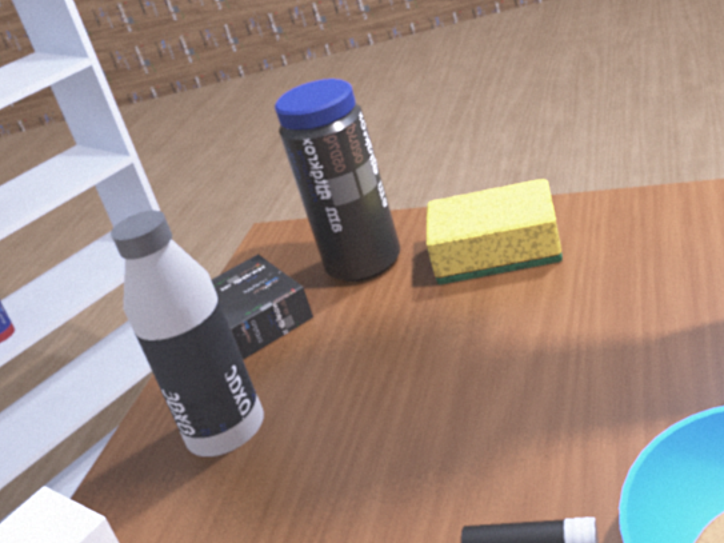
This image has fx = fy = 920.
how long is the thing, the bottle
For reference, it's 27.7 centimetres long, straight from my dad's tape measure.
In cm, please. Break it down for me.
True span ≈ 27.7 cm, as given
No estimate is needed, so the answer is 27.7 cm.
